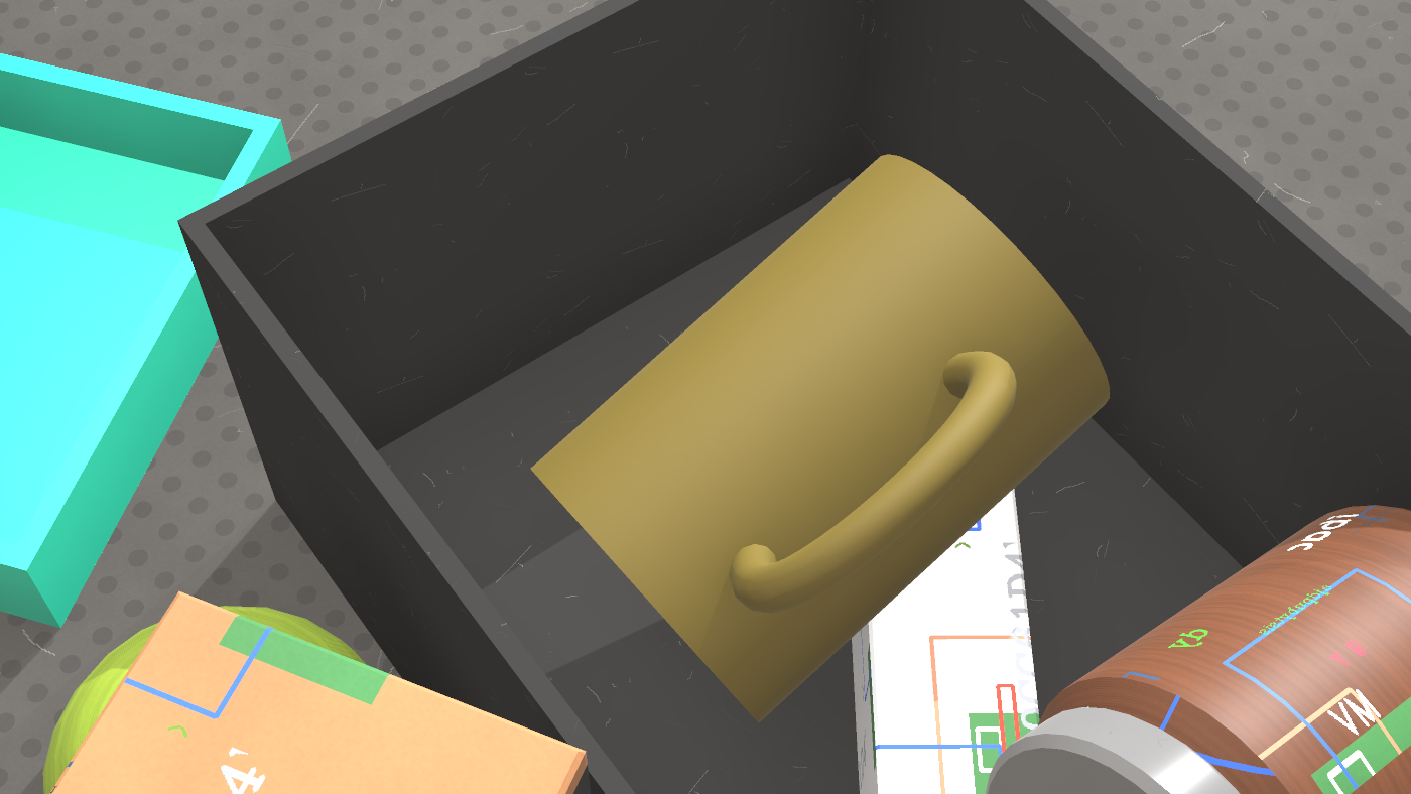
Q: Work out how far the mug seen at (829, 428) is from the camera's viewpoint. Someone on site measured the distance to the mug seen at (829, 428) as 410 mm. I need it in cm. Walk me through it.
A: Distance from the camera ≈ 41.0 cm (given)
So the depth is 41.0 cm.
